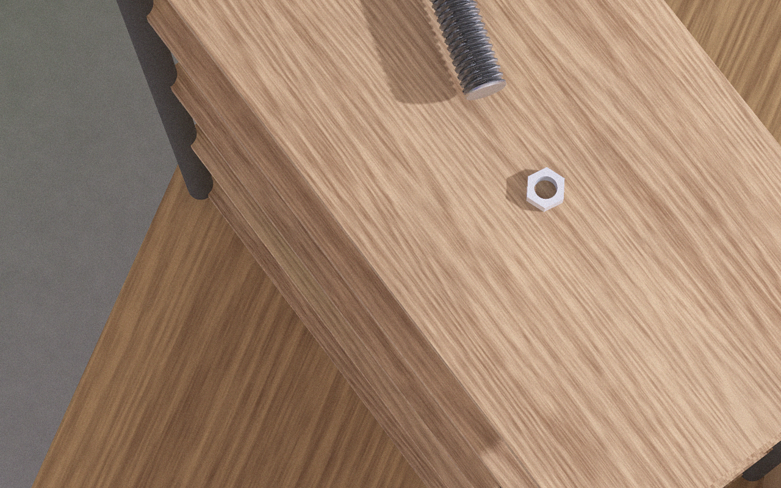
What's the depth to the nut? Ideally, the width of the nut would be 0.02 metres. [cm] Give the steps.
Actual span: about 1.6 cm
Opposite edges: (527, 188), (563, 190)
Span in pixels = sqrt((563 - 527)^2 + (190 - 188)^2) = 36 px
Focal length: about 2640 px
Distance = focal length * actual span / span in pixels = 2640 * 1.6 / 36 = 117.3 cm
